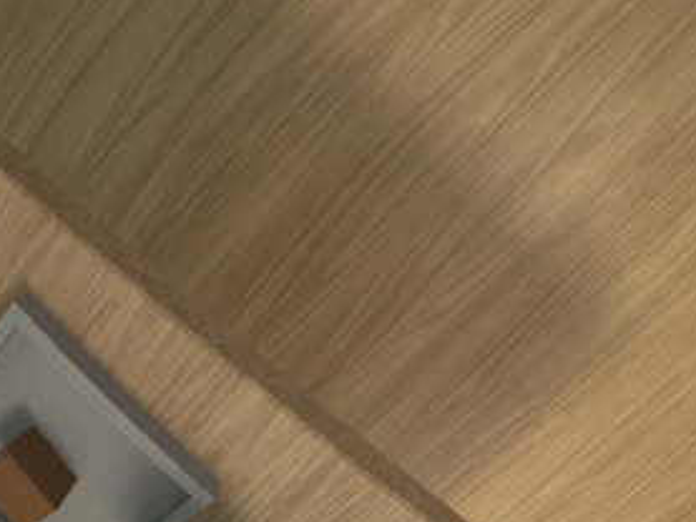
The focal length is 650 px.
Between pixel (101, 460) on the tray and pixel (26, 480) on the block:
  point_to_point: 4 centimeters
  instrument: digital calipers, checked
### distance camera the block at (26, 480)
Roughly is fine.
25 centimeters

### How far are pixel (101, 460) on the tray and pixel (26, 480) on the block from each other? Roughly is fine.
4 centimeters

